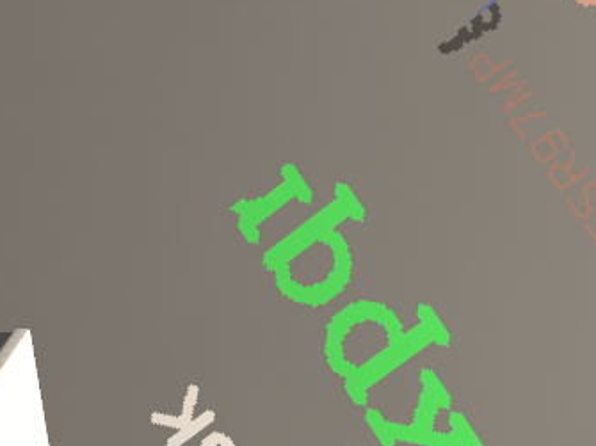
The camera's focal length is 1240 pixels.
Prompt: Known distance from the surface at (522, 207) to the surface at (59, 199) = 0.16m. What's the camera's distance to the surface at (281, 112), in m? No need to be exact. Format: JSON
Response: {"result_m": 0.4}

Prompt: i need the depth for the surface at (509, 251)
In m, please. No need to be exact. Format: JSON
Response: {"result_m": 0.38}

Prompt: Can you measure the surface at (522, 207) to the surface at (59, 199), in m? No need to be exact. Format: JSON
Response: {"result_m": 0.16}

